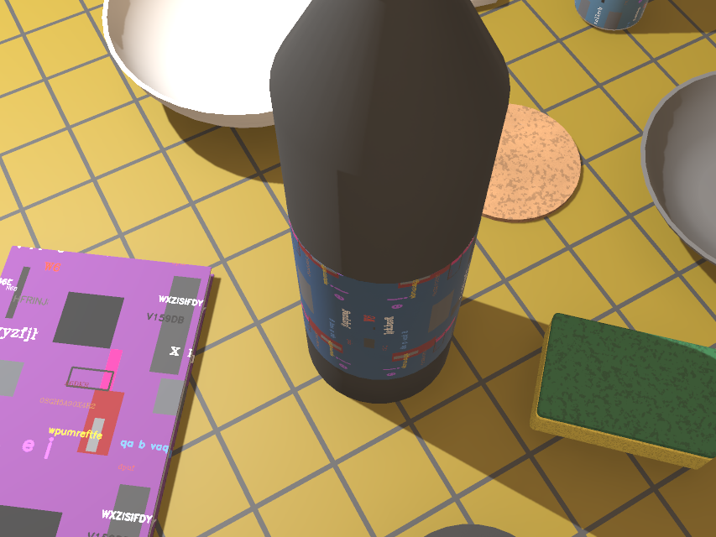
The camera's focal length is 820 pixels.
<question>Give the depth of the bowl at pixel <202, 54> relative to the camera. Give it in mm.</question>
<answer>It's roughly 607 millimeters from the lens.</answer>
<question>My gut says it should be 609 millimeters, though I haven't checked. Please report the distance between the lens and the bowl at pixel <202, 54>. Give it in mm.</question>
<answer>Around 607 millimeters.</answer>
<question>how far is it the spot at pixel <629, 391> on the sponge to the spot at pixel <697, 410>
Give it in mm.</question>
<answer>It comes to 38 millimeters.</answer>
